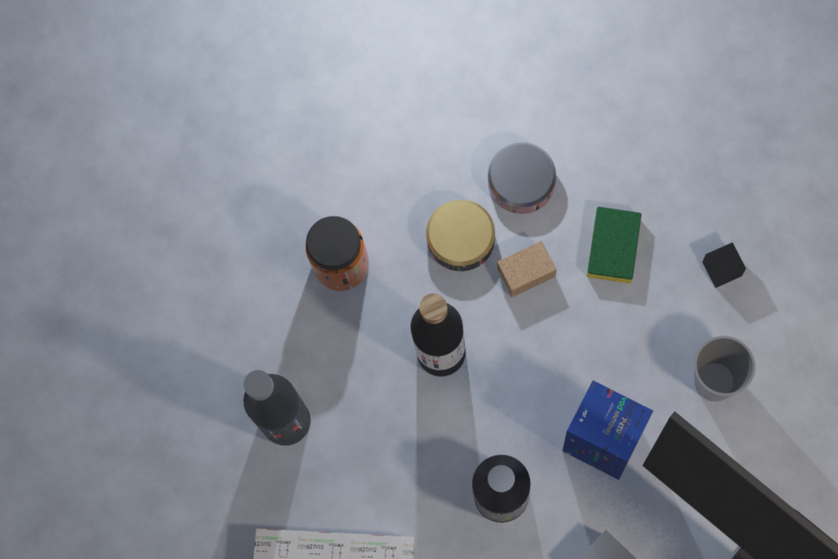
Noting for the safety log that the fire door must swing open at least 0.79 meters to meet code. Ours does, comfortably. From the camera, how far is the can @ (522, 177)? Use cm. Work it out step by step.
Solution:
Physical span ≈ 8.3 cm
Edges: (488, 178), (555, 178)
Apparent span = 555 - 488 = 67 px
Focal length ≈ 1600 px
Depth = focal length × physical span / apparent span = 1600 × 8.3 / 67 = 198.2 cm
